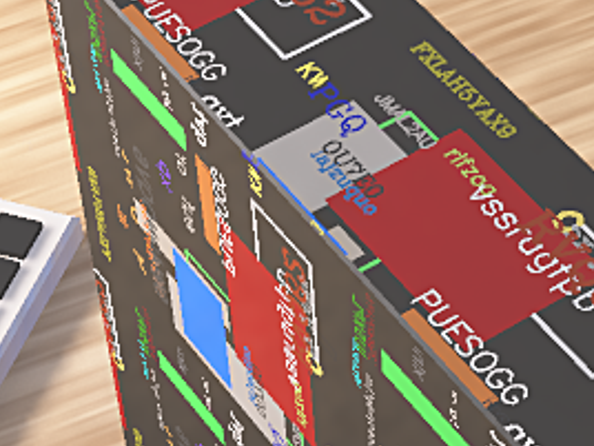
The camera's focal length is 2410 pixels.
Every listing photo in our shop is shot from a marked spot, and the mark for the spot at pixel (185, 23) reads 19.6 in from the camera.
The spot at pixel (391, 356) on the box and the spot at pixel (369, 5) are 3.3 in apart.
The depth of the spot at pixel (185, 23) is 19.6 in.
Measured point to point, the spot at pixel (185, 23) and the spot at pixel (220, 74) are 0.7 in apart.
